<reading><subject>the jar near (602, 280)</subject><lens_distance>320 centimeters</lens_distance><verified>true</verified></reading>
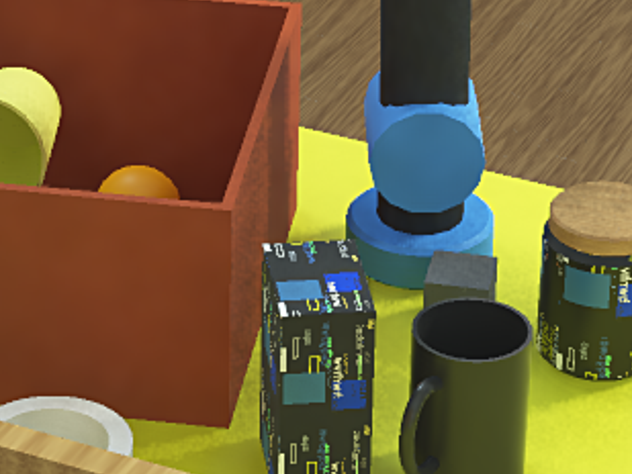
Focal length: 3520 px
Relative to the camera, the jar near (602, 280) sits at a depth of 320 centimeters.
